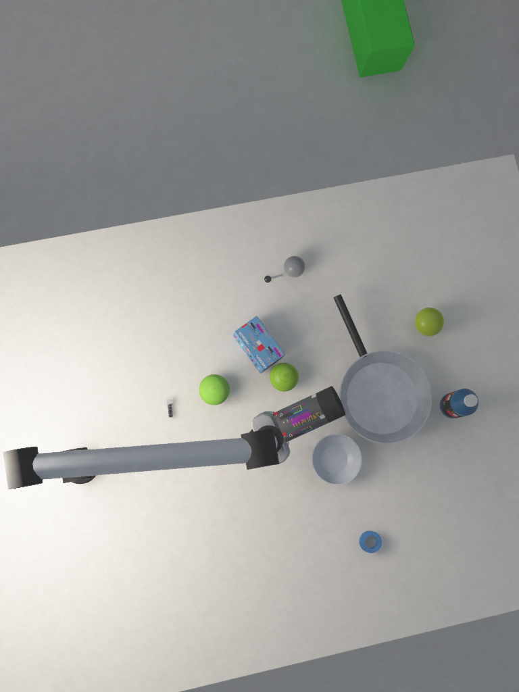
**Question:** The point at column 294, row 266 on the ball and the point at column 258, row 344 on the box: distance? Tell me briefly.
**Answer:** My estimate is 23 centimeters.

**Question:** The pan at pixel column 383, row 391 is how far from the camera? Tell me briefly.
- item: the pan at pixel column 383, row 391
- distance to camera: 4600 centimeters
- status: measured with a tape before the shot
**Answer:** I think there's been a mix-up: it looks like 233 centimeters, not 4600 centimeters.

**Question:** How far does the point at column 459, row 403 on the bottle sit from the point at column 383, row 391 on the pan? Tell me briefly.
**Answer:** 21 centimeters

